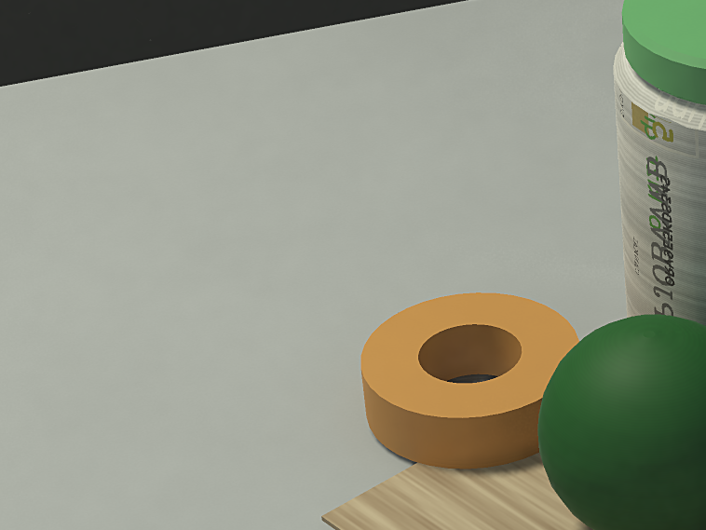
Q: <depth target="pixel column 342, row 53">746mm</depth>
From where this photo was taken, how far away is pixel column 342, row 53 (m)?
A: 0.746 m
